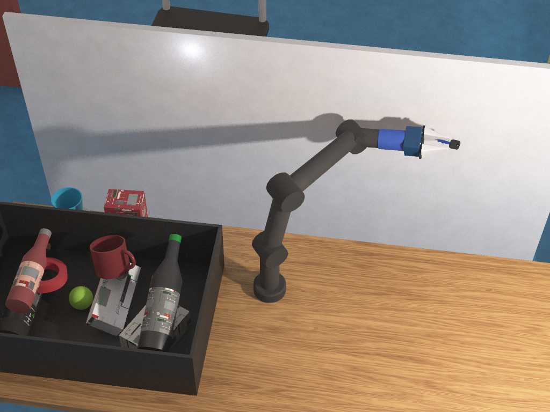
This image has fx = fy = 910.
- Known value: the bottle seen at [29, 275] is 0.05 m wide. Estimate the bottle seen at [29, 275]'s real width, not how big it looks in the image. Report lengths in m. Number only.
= 0.05
